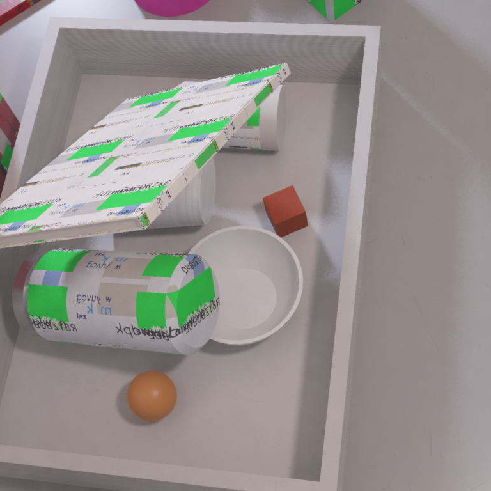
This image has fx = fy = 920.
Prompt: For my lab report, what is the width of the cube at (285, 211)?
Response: About 30 mm.

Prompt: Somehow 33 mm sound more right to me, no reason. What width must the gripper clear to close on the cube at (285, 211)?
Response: About 30 mm.

